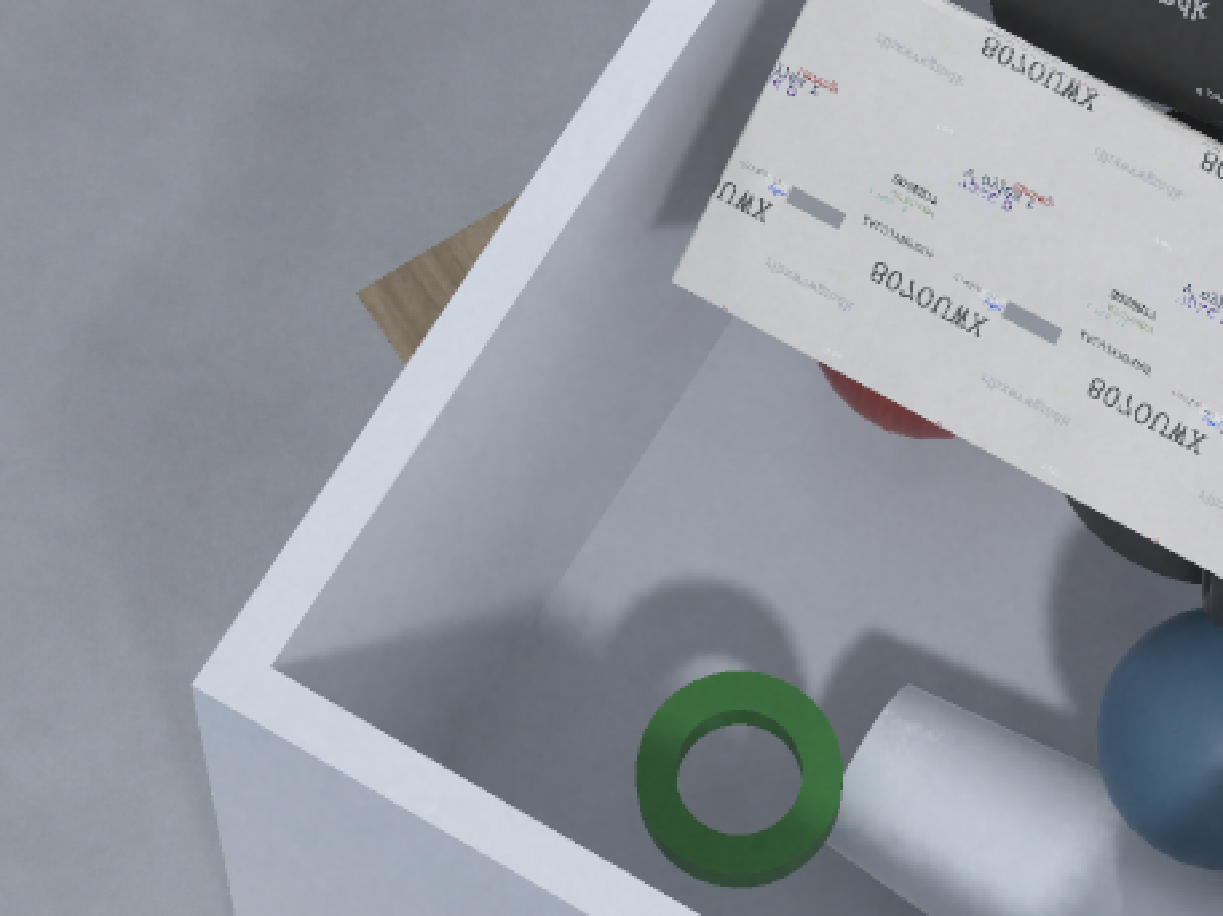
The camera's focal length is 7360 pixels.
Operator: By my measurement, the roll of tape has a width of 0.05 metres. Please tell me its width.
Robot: 0.05 metres
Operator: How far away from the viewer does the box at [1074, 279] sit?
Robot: Roughly 1.72 metres
